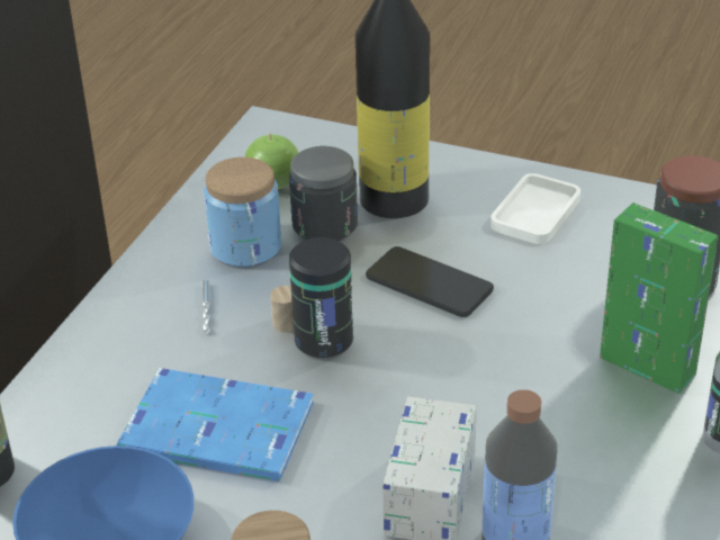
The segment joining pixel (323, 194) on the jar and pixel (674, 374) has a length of 0.46 meters.
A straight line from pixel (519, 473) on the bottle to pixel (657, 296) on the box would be 0.3 meters long.
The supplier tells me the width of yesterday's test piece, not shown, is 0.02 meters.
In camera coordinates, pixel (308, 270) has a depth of 1.51 meters.
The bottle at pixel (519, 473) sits 1.26 meters from the camera.
